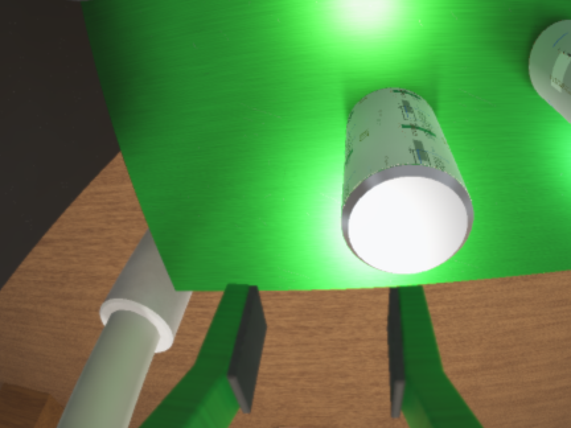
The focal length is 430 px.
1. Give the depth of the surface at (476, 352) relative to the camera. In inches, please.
58.8
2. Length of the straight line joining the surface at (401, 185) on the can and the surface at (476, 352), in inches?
62.2
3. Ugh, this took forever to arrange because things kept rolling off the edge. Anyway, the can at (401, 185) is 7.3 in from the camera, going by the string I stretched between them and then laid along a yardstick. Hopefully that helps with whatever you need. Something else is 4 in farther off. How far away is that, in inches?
11.3
